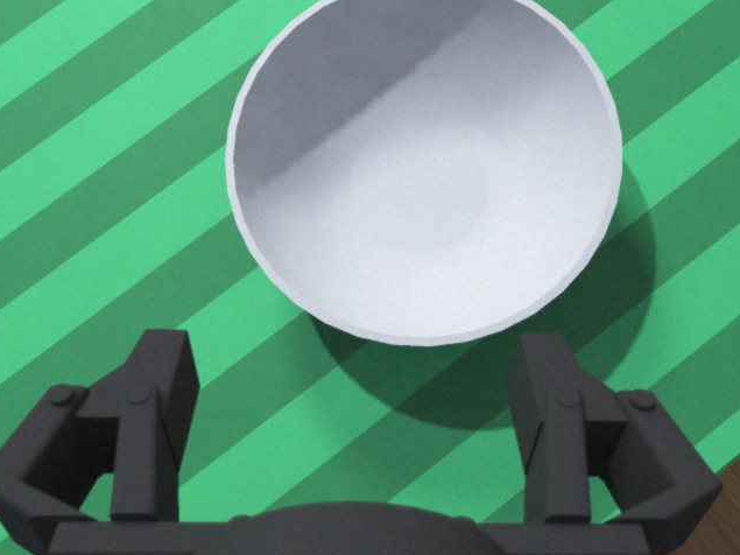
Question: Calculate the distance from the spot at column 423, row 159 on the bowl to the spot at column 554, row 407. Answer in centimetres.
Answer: 16.9

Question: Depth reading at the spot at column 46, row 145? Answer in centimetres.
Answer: 29.8

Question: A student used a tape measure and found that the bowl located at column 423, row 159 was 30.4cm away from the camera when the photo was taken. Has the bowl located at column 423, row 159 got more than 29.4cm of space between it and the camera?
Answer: Yes

